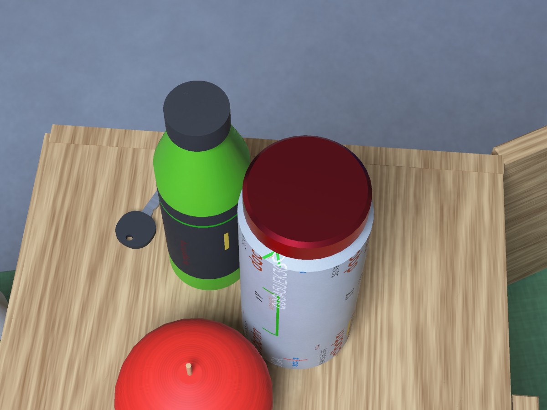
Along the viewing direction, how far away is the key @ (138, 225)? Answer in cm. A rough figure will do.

About 60 centimetres from the camera.

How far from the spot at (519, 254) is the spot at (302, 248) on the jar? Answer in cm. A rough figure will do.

Somewhere around 39 centimetres.

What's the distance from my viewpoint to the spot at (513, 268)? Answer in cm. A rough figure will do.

81 centimetres or so.

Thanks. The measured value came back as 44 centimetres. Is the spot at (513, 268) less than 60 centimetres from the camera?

Yes

